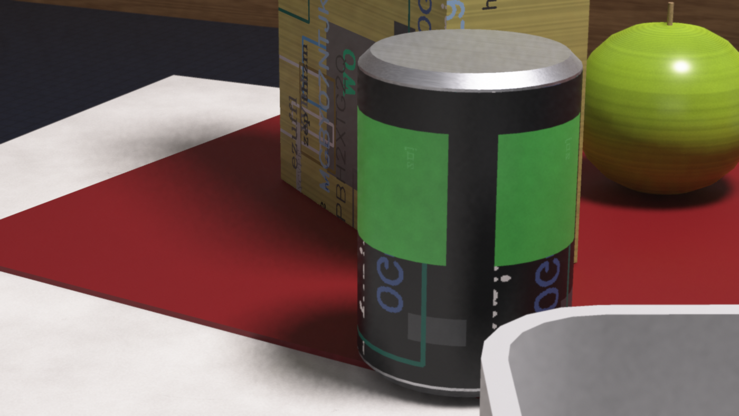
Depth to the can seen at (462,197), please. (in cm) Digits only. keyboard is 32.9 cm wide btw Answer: 49.7
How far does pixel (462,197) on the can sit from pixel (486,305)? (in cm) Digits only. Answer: 3.8
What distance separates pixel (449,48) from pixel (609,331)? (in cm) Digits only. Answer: 11.8
